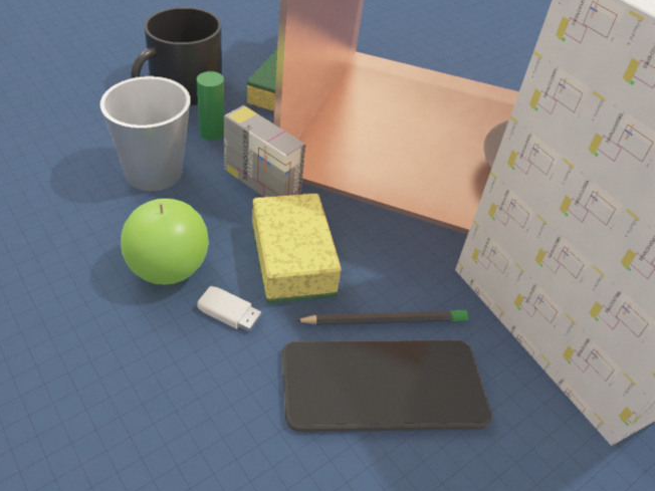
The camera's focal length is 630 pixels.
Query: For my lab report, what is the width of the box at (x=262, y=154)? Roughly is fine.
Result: approx. 9 cm
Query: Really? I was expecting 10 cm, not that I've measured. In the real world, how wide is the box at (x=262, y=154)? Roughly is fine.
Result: approx. 9 cm
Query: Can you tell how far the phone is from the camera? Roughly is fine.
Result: approx. 47 cm
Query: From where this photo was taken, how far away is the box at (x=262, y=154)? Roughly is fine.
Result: approx. 59 cm
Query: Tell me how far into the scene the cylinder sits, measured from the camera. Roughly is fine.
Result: approx. 66 cm
